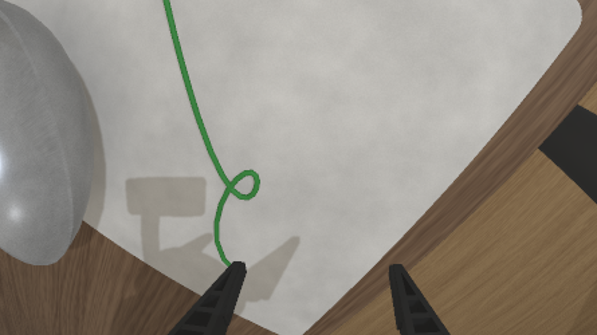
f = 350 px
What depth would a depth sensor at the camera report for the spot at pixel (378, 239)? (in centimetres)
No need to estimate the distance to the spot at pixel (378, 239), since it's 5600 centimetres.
I think there's been a mix-up: it looks like 22.8 centimetres, not 5600 centimetres.
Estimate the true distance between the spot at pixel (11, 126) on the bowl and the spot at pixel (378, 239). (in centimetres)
32.5 centimetres
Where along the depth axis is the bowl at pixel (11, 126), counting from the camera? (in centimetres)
23.4 centimetres
